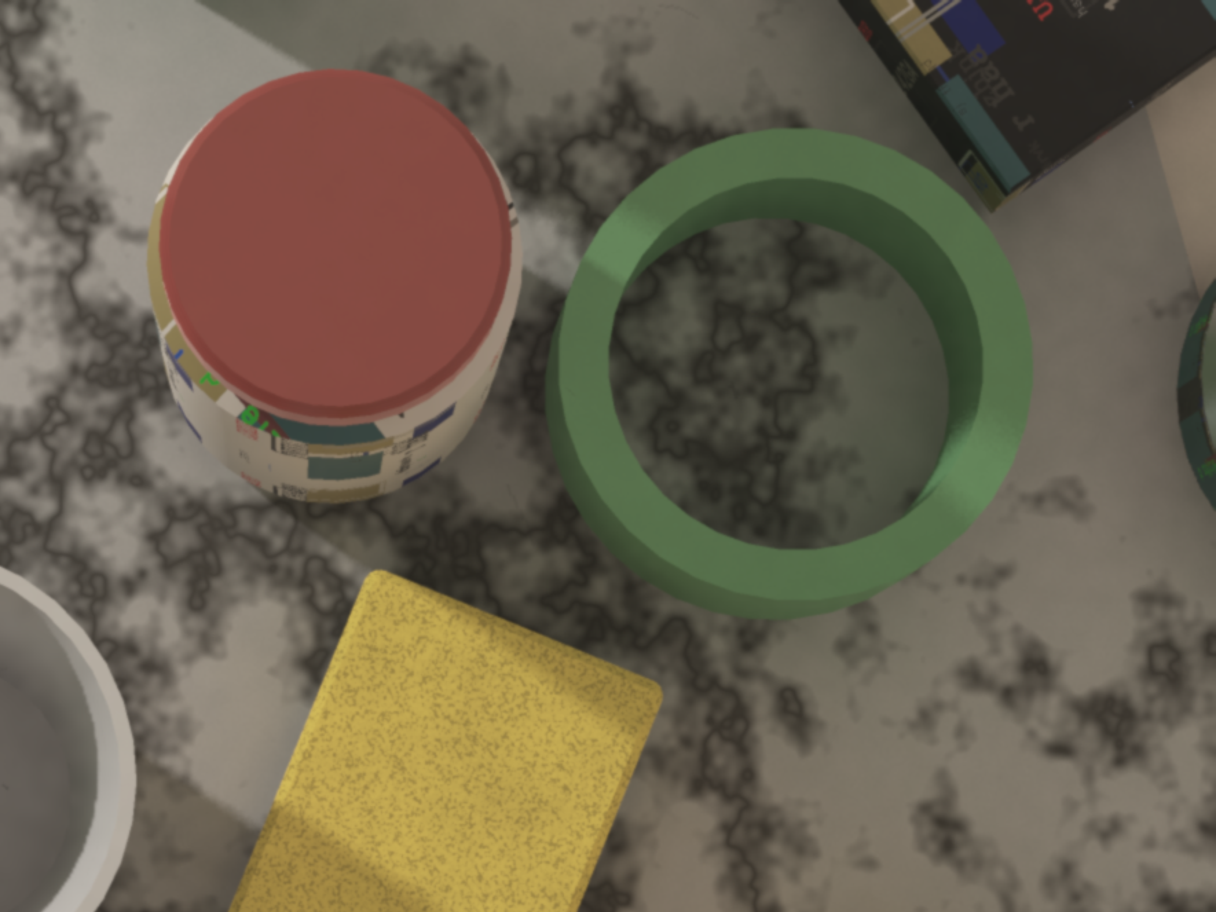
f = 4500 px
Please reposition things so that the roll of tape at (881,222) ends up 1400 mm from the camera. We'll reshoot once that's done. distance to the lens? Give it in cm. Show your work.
Real span ≈ 9.6 cm
Endpoints: (568, 294), (1012, 458)
Span in the image = √((1012 - 568)² + (458 - 294)²) = 473 px
Depth = focal length × real span / span in the image = 4500 × 9.6 / 473 = 91.3 cm
